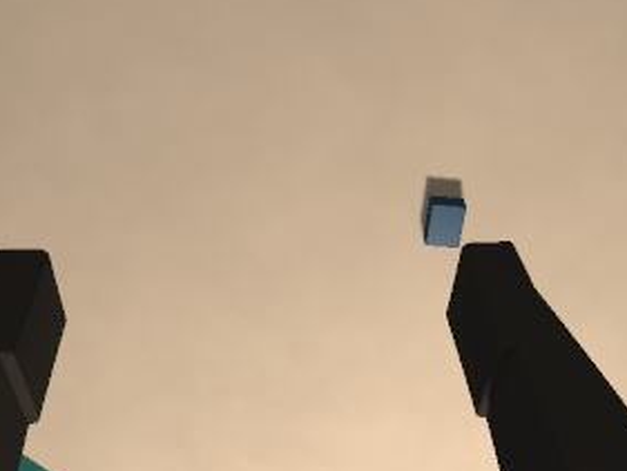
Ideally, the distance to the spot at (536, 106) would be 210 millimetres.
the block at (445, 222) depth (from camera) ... 352 millimetres
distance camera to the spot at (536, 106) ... 333 millimetres
